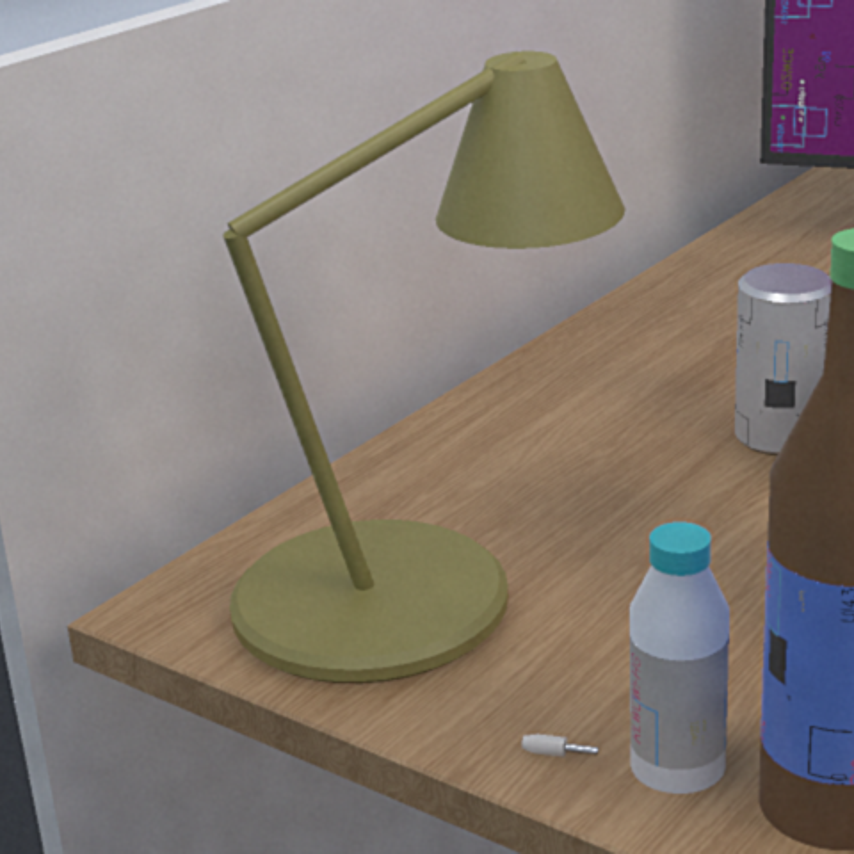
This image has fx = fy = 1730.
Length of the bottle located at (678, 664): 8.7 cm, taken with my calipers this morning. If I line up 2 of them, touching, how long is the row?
That comes to 17.4 cm.

